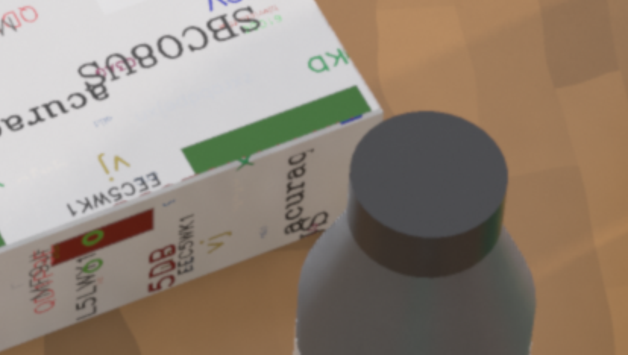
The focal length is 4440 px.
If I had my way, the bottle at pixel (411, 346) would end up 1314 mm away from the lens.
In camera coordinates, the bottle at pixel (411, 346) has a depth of 850 mm.
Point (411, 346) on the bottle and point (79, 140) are 132 mm apart.
